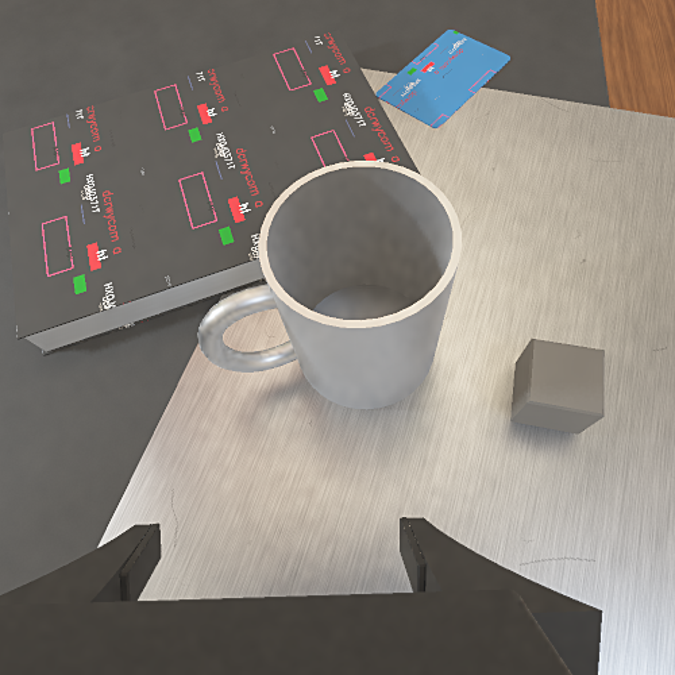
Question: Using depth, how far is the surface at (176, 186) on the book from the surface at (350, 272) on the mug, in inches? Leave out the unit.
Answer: 4.7

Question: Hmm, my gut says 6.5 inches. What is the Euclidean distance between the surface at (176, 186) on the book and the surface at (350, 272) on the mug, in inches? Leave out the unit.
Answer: 4.7

